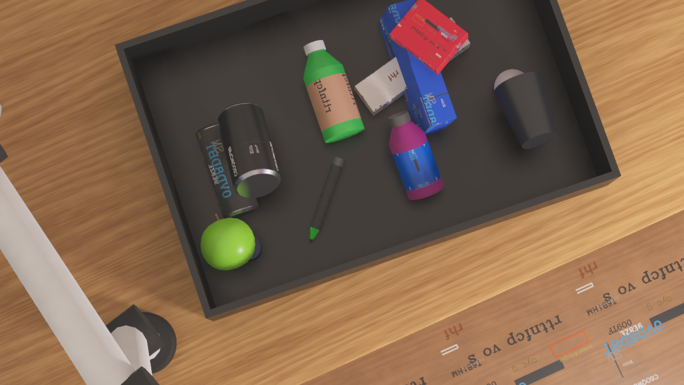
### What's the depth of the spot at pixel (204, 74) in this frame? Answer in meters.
Approx. 2.31m

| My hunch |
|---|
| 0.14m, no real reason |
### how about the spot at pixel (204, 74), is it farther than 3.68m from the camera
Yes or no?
No

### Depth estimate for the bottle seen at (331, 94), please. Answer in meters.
Approx. 2.25m

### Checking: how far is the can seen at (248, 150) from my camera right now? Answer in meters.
Approx. 2.17m

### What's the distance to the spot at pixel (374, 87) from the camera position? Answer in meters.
Approx. 2.27m

